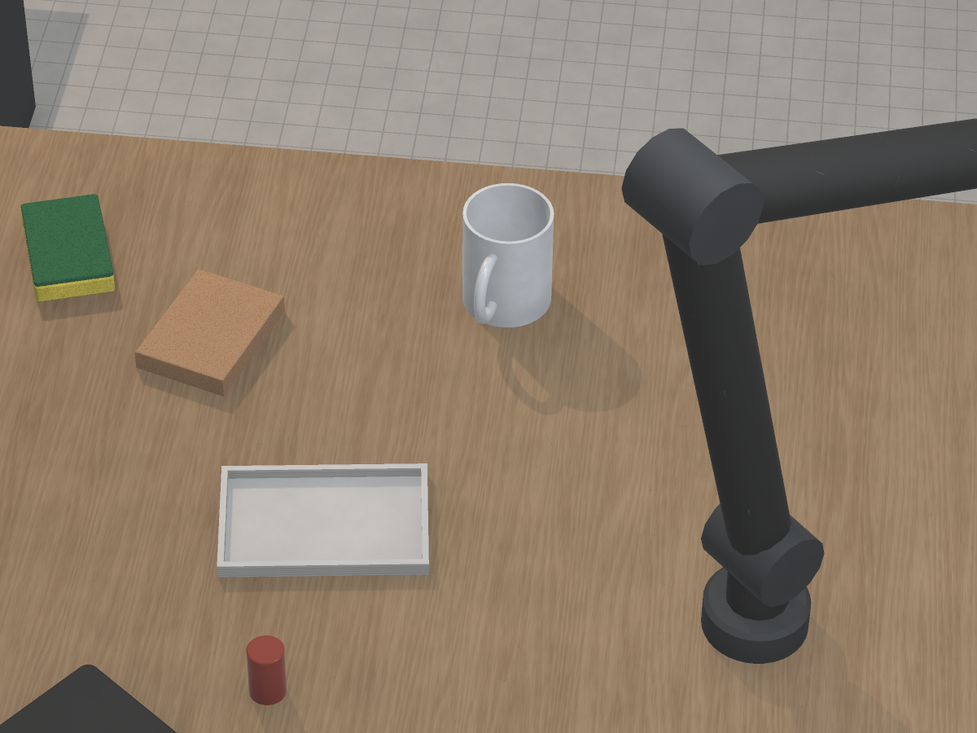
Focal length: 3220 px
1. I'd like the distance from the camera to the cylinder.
It's about 246 cm away.
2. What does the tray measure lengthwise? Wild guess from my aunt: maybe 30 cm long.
About 17 cm.
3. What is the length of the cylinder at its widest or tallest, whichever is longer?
Approximately 6 cm.
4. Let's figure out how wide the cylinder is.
About 3 cm.
